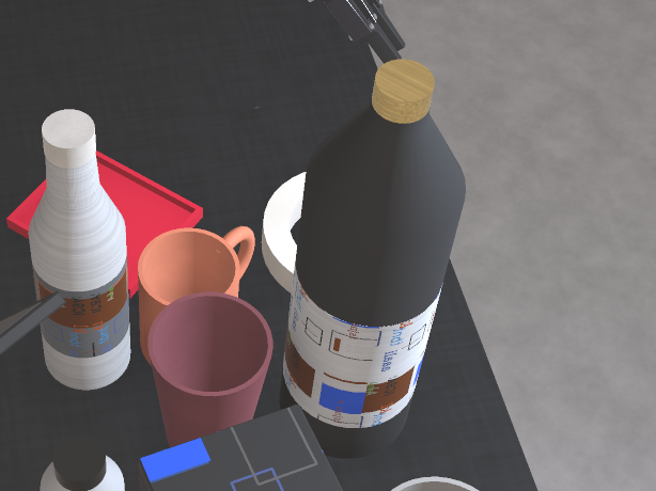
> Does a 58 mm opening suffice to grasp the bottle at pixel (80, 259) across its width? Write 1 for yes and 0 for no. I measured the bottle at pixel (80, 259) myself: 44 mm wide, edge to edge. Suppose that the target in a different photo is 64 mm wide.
1
